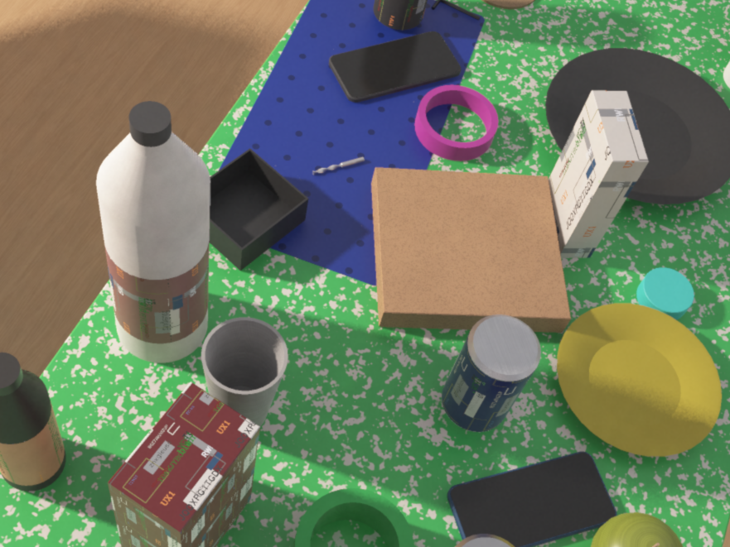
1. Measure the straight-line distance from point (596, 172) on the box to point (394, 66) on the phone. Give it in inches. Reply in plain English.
A straight line from point (596, 172) on the box to point (394, 66) on the phone would be 12.5 inches long.
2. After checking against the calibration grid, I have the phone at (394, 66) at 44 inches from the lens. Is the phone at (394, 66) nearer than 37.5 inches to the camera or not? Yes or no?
no
